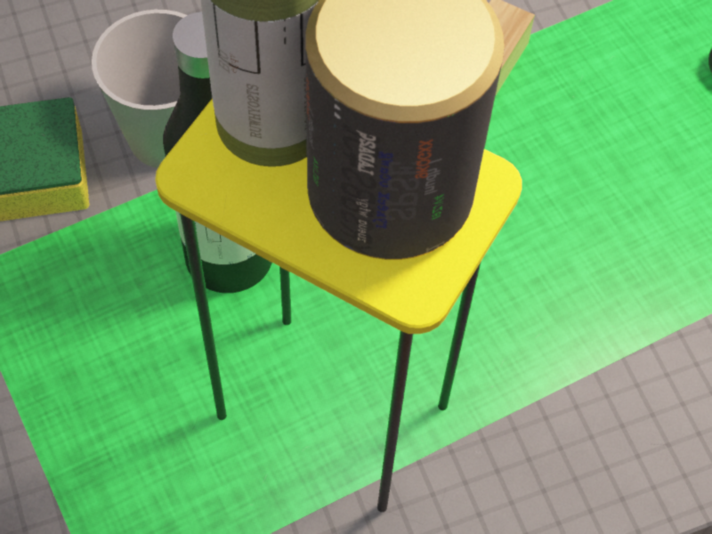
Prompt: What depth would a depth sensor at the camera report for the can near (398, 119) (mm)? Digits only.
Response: 454

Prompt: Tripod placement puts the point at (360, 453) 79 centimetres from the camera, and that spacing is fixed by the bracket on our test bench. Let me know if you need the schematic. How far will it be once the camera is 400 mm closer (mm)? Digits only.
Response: 390

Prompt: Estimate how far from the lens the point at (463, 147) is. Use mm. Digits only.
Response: 482

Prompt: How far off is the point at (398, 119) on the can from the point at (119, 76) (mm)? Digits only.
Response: 453

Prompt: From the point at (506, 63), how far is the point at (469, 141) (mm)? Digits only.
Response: 442

